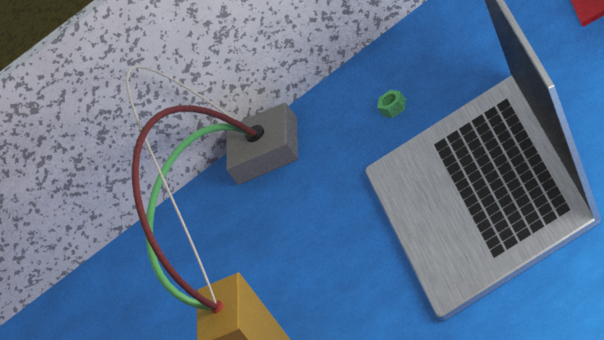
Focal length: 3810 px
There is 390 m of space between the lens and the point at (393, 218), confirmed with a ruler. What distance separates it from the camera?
I think there's been a mix-up: it looks like 4.82 m, not 390 m.
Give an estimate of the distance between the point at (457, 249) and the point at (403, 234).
0.1 m
